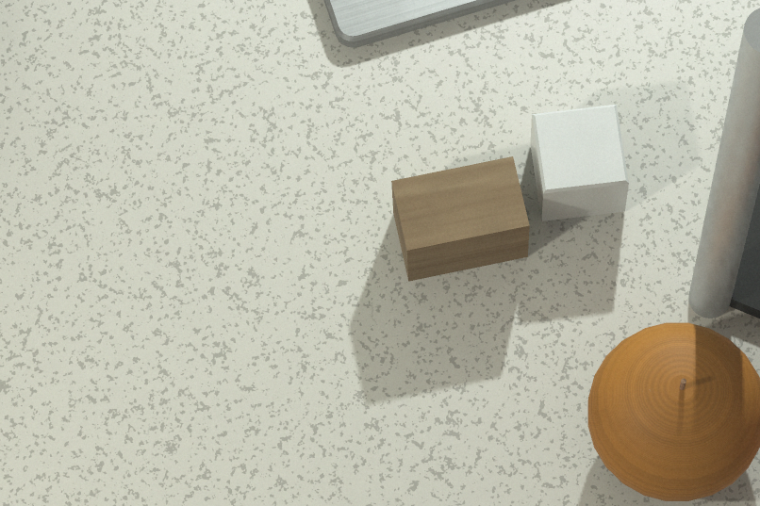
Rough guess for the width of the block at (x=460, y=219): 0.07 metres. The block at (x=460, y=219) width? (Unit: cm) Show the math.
Distance from the camera ~ 150.4 cm
Edge pixels: (397, 231), (524, 205)
Apparent size = sqrt((524 - 397)**2 + (231 - 205)**2) = 130 px
Focal length ~ 3160 px
Real size = distance from the camera * apparent size / focal length = 150.4 * 130 / 3160 = 6.2 cm
